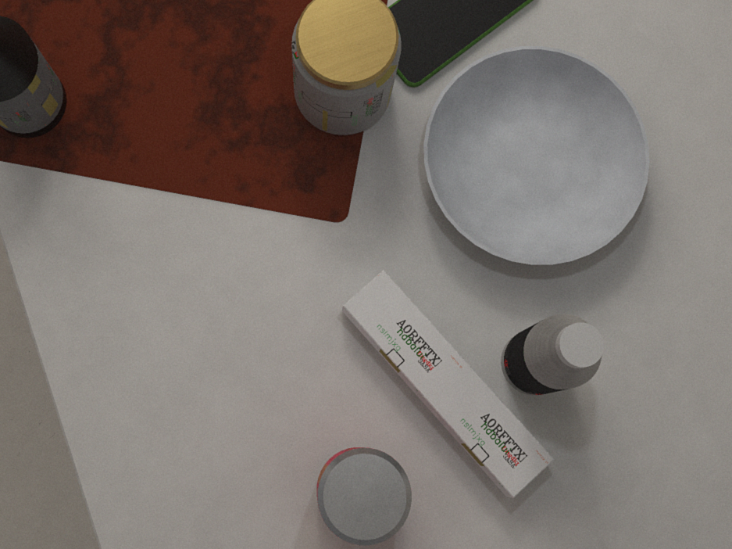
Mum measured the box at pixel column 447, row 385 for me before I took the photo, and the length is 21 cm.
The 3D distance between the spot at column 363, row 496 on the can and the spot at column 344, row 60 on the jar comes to 33.5 cm.
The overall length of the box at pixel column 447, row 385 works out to 21 cm.
